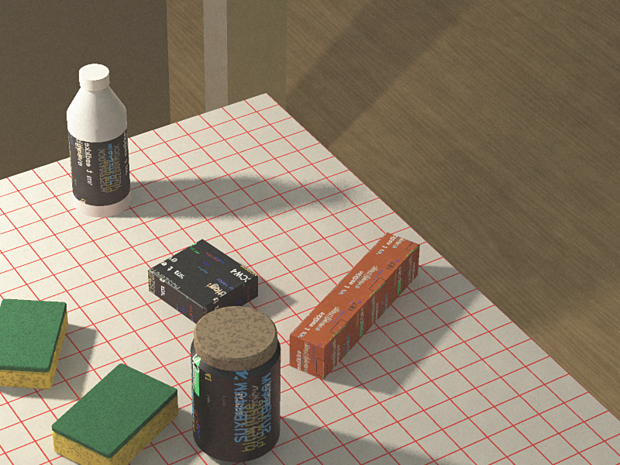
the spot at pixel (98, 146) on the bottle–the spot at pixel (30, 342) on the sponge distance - 0.24 m
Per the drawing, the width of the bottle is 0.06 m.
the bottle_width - 0.06 m
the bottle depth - 1.9 m
